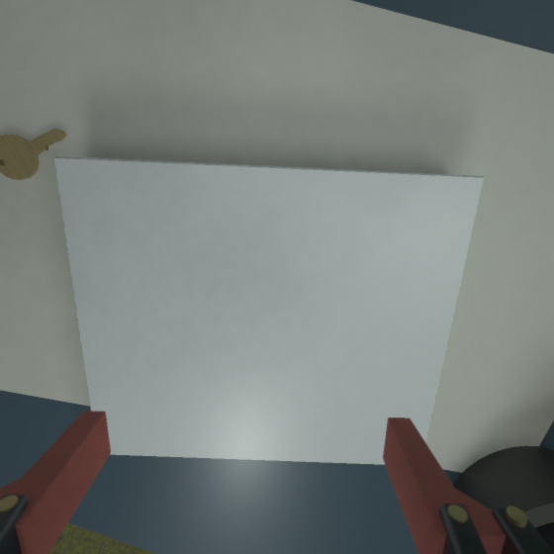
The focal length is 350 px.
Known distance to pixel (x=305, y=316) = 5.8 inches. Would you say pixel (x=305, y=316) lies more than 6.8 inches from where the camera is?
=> no
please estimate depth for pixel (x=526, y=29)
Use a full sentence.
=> Along the camera's viewing axis, pixel (x=526, y=29) is 5.4 inches out.
